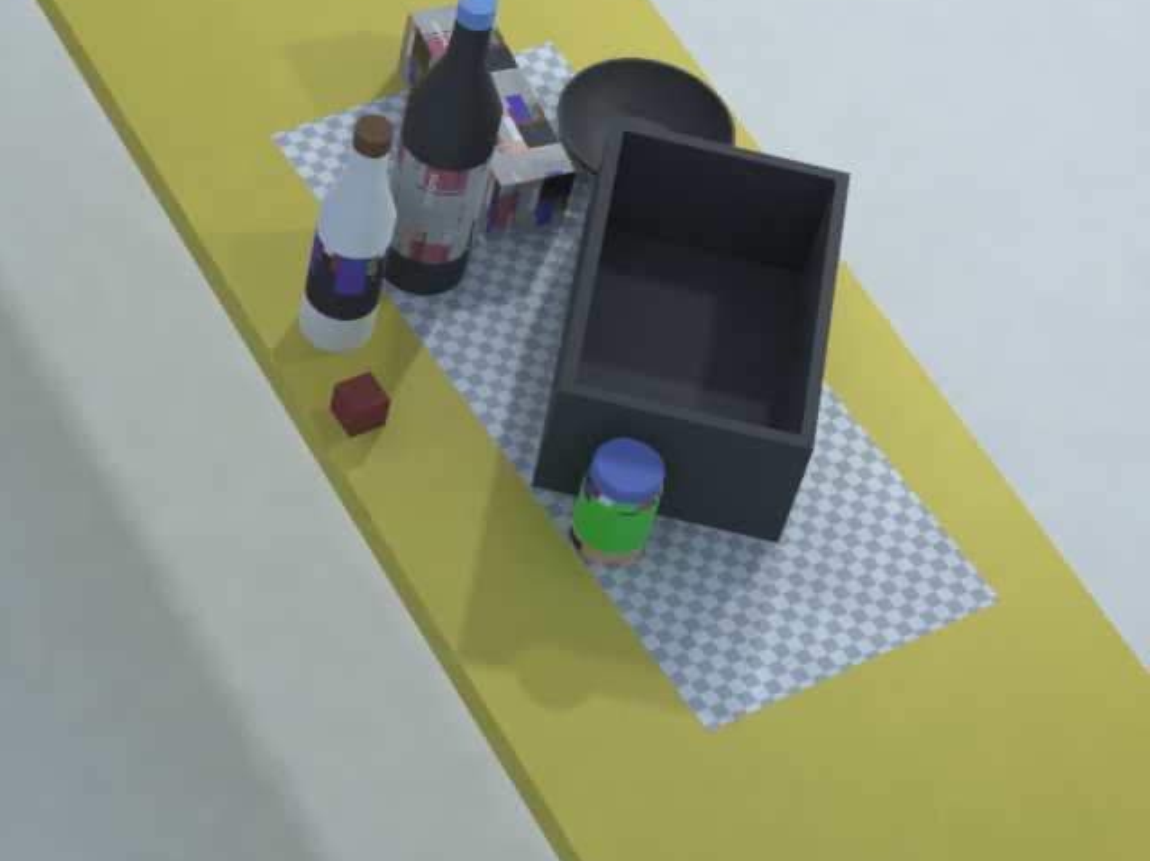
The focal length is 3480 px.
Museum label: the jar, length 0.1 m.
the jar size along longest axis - 0.1 m
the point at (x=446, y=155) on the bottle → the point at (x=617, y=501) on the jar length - 0.3 m
